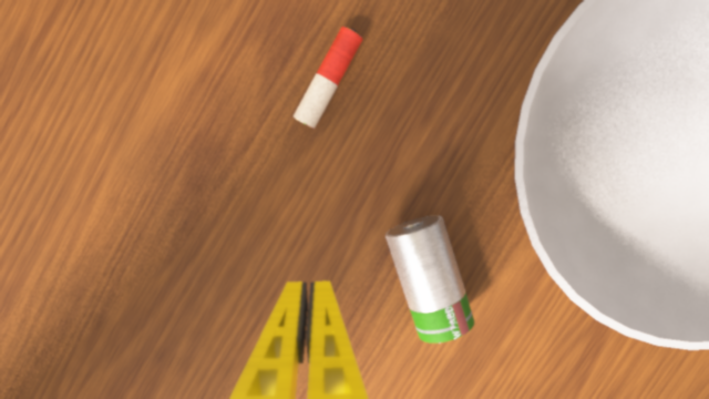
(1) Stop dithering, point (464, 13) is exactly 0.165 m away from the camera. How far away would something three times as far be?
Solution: It works out to 0.495 m.
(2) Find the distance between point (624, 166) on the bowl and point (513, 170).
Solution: The direct distance between point (624, 166) on the bowl and point (513, 170) works out to 0.036 m.
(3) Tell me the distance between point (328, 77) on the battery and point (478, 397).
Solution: Measured in 3D, the distance from point (328, 77) on the battery to point (478, 397) is 0.124 m.
